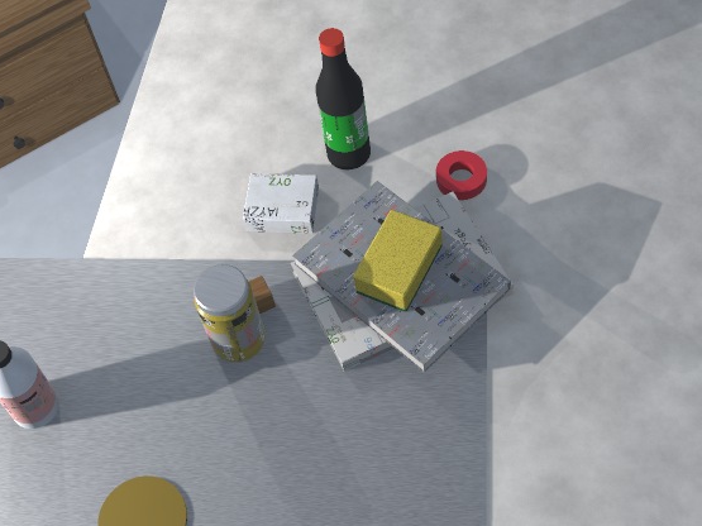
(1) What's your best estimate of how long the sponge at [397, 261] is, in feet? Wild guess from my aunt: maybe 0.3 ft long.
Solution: The span of the sponge at [397, 261] along its longest direction is 0.4 ft.
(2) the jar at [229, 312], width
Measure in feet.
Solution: In reality, the jar at [229, 312] is 0.2 ft wide.
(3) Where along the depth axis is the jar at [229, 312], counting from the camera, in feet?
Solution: The camera is separated from the jar at [229, 312] by 4.5 ft.
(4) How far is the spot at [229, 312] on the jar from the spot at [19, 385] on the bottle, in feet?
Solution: The segment joining the spot at [229, 312] on the jar and the spot at [19, 385] on the bottle has a length of 0.8 ft.
